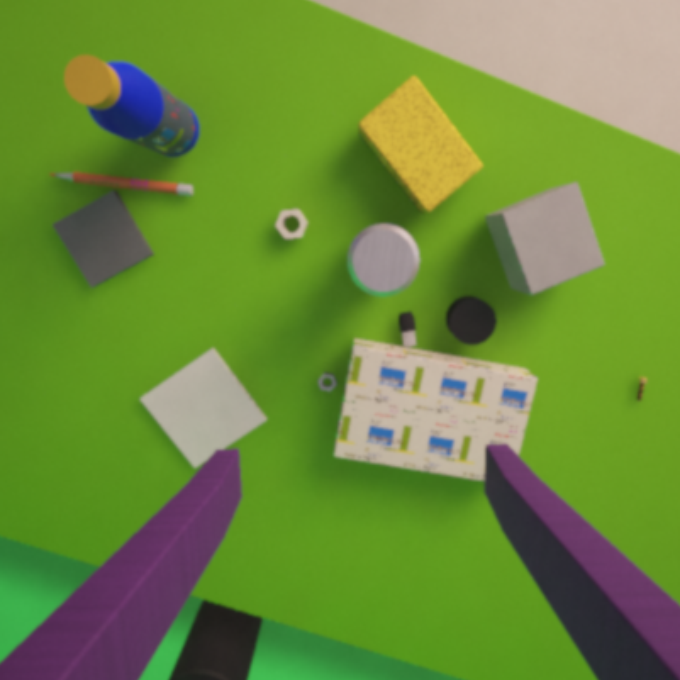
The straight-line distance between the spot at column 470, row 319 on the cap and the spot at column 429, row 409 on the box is 3.7 in.
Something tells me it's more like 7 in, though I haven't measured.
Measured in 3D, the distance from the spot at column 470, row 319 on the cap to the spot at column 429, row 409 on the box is 3.7 in.
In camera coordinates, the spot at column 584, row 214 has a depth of 17.3 in.
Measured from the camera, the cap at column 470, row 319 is 19.6 in away.
